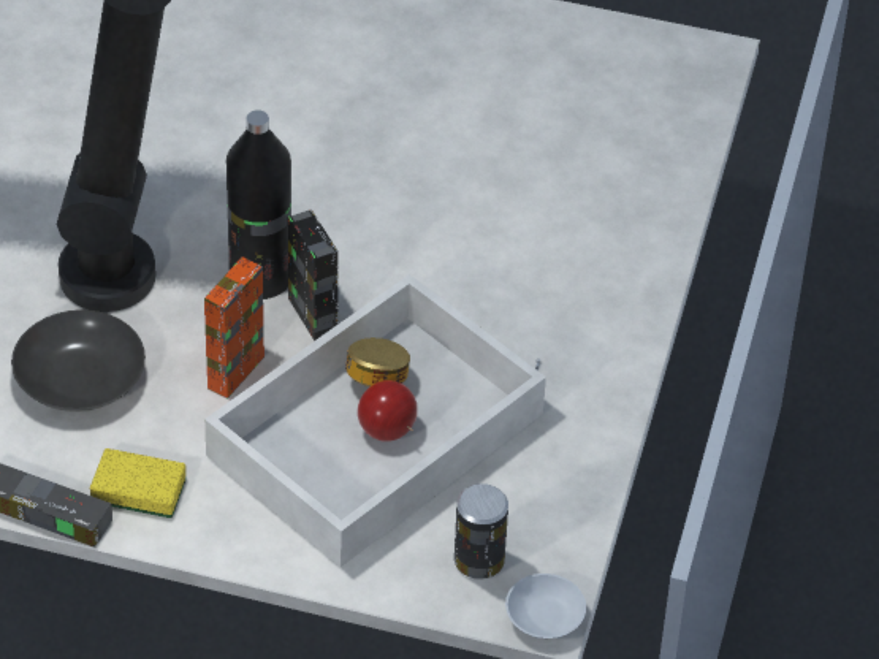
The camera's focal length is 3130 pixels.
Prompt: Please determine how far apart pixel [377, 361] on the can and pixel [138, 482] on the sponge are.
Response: 36 cm

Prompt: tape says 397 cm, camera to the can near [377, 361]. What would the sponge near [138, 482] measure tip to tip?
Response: 11 cm

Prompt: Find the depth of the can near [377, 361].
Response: 397 cm

